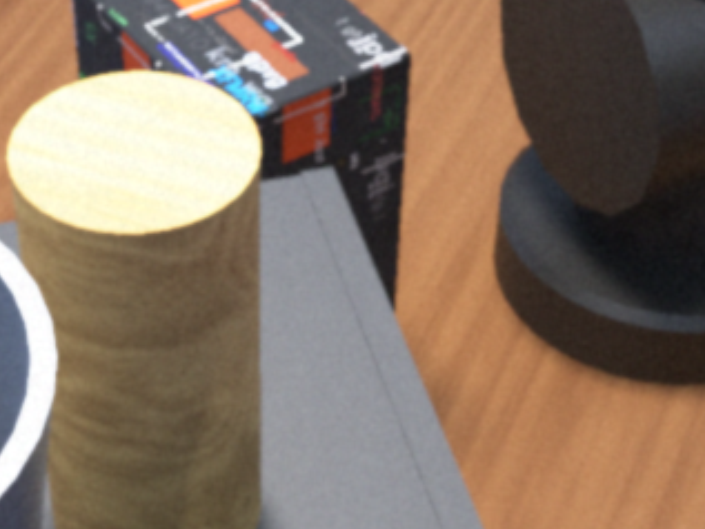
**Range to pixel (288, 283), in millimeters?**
405 mm.

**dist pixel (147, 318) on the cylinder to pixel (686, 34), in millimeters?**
356 mm.

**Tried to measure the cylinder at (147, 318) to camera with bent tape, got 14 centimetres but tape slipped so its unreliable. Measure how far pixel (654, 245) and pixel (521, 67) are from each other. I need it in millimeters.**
79 mm.

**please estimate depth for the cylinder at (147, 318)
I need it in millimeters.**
300 mm.

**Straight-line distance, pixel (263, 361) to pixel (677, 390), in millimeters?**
348 mm.

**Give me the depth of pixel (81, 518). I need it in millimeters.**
338 mm.

